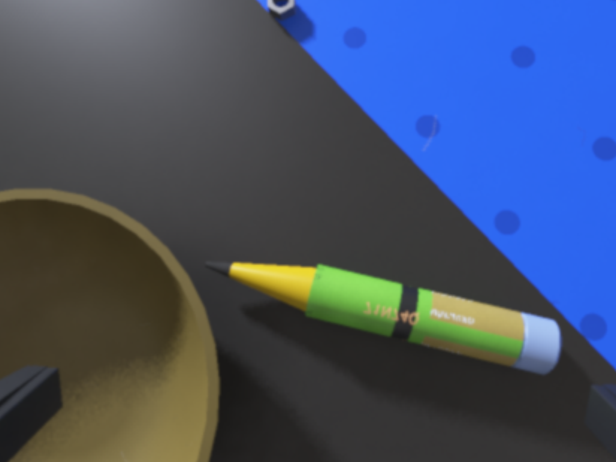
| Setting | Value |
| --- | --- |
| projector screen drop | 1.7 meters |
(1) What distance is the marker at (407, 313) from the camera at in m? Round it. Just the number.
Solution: 0.13
